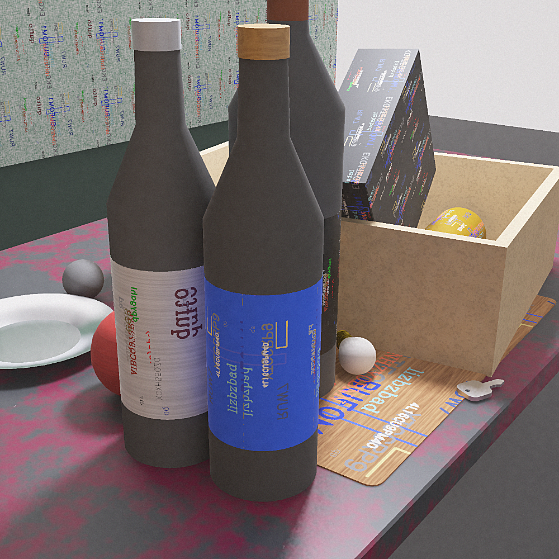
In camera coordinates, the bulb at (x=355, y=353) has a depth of 0.682 m.
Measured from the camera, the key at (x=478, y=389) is 0.671 m away.
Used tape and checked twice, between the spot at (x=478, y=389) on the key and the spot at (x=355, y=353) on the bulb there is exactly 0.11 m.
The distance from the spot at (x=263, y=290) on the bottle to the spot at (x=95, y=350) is 0.218 m.
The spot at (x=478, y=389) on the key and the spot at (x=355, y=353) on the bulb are 0.11 m apart.
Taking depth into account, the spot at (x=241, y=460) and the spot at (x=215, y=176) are 0.534 m apart.
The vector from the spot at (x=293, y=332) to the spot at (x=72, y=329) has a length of 0.359 m.
